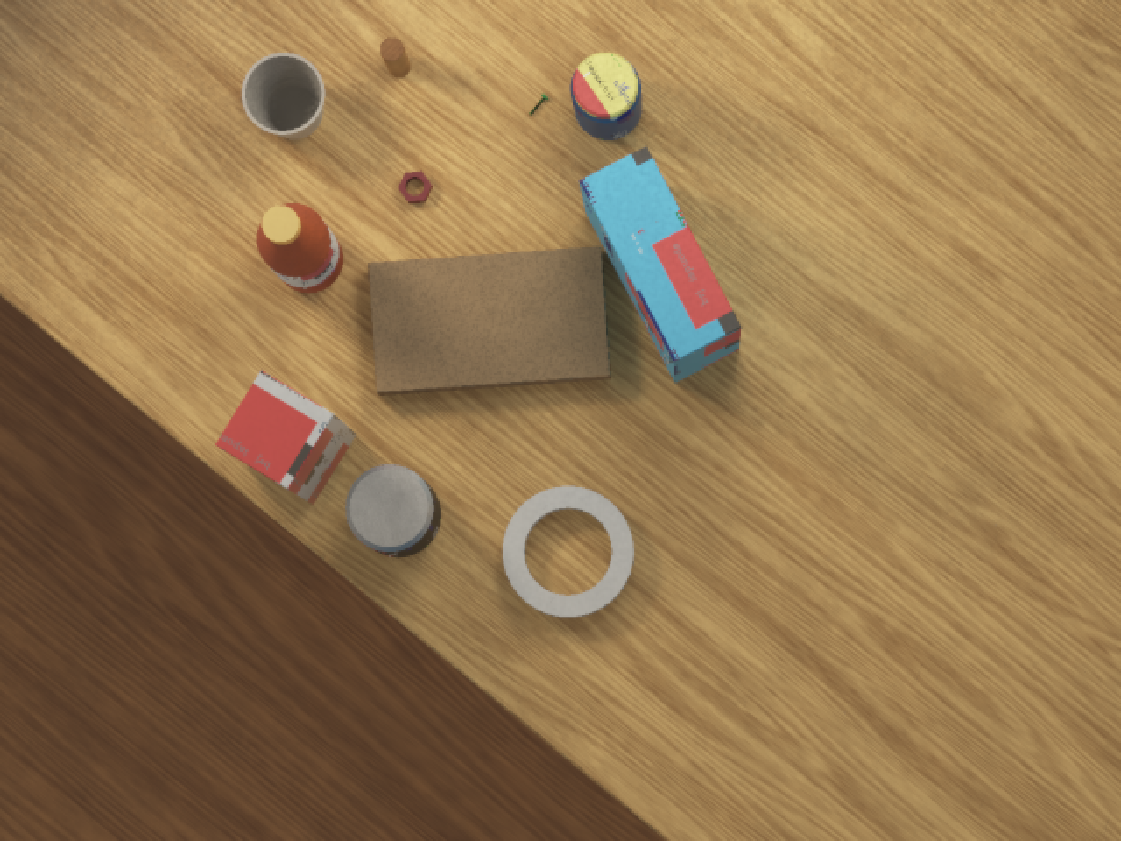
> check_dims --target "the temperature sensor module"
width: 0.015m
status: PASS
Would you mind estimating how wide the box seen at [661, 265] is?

Measured across, the box seen at [661, 265] comes to 0.07m.

